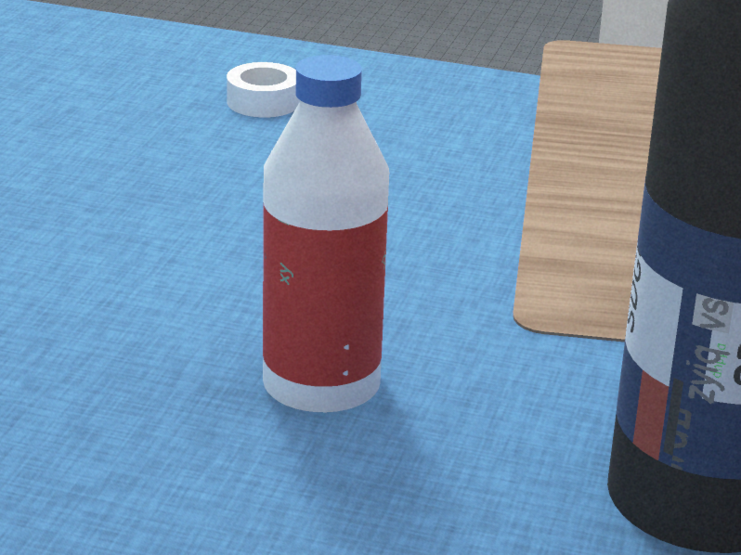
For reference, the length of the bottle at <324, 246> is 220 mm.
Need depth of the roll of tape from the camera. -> about 1403 mm
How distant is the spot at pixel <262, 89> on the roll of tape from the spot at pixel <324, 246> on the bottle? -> about 453 mm
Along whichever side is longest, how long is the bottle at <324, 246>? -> 220 mm
